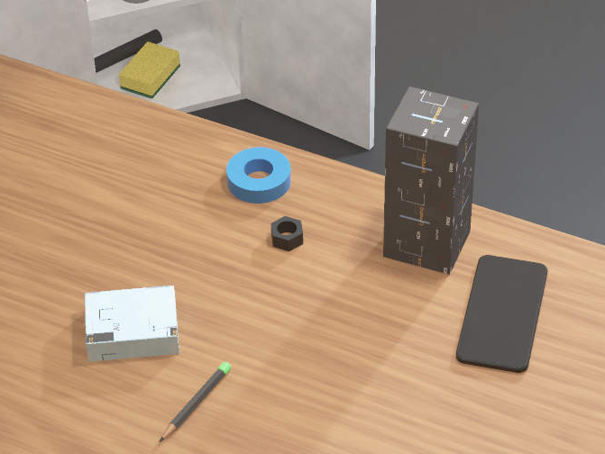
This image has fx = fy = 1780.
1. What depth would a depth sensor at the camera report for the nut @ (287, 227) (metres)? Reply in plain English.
The scene depth at the nut @ (287, 227) is 1.88 m.
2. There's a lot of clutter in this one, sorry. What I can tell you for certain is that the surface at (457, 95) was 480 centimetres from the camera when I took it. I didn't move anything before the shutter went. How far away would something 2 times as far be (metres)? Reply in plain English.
It works out to 9.6 m.
